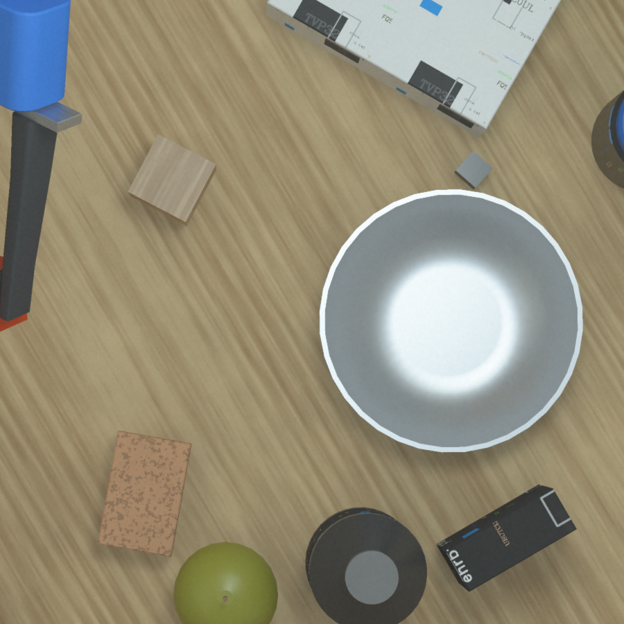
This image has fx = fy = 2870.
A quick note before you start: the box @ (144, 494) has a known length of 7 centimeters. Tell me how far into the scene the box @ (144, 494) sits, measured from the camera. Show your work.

Actual span = 7.0 cm (given)
Edge pixels: (134, 550), (154, 437)
Span in pixels = √((154 - 134)² + (550 - 437)²) = 115 px
Distance from the camera = focal length · actual span / span in pixels = 2870 · 7.0 / 115 = 174.7 cm
